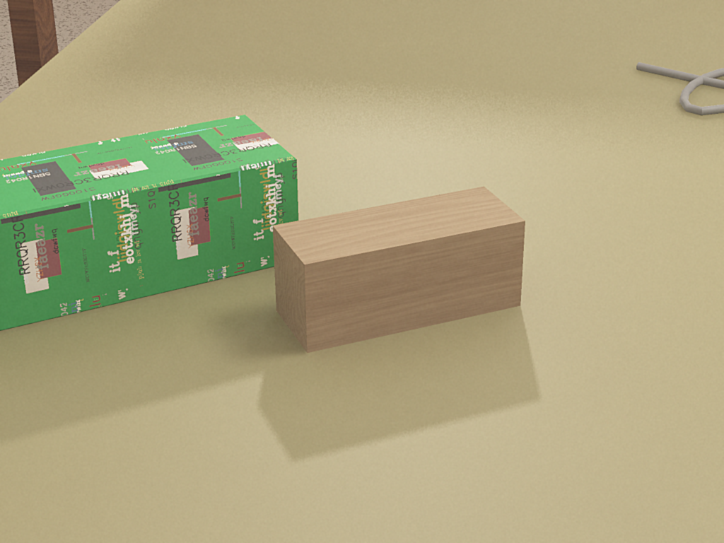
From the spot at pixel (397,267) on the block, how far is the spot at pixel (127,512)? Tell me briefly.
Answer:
About 12.4 centimeters, straight-line.
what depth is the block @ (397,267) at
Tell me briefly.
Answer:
About 44.4 centimeters.
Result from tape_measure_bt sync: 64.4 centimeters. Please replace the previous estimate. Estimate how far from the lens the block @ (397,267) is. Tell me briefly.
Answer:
That's 64.4 centimeters.
